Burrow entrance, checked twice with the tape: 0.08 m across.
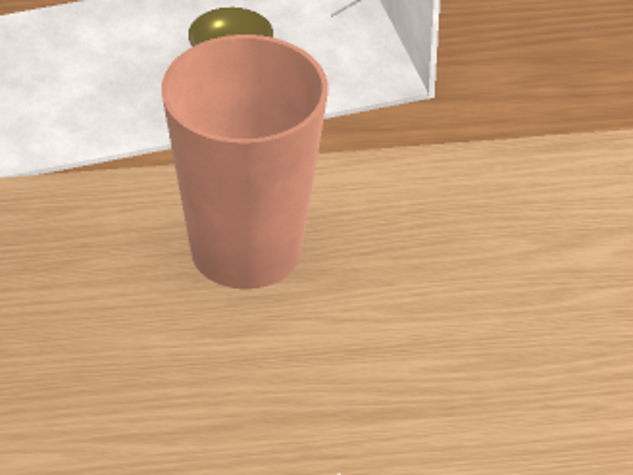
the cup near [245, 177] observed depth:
1.31 m
